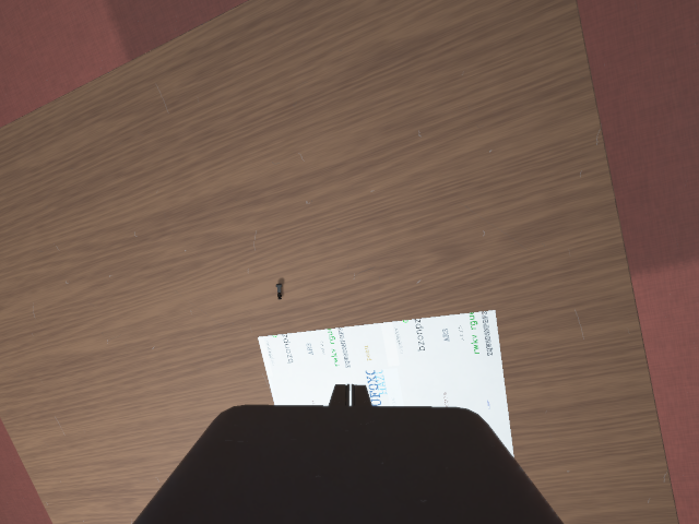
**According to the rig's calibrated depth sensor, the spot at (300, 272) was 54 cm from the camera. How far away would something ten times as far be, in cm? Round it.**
540

